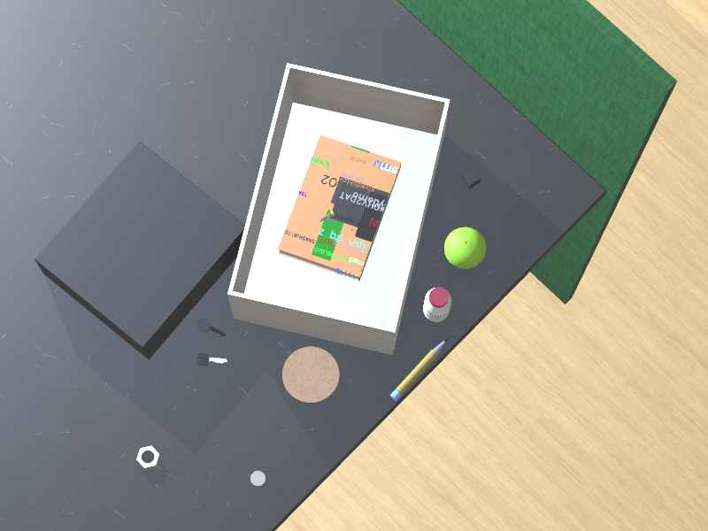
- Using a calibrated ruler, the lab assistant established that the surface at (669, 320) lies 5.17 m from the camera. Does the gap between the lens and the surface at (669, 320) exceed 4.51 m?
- yes
